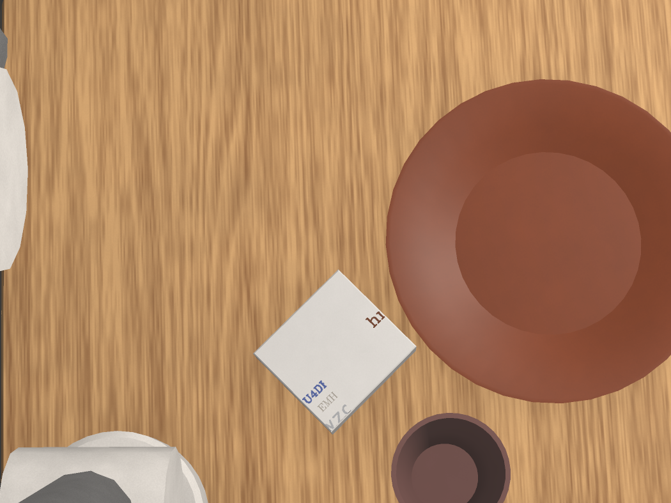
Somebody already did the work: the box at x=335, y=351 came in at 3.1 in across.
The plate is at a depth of 38.5 in.
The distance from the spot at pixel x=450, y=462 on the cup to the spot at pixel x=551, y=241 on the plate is 6.5 in.
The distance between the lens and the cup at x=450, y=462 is 37.5 in.
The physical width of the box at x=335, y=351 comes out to 3.1 in.
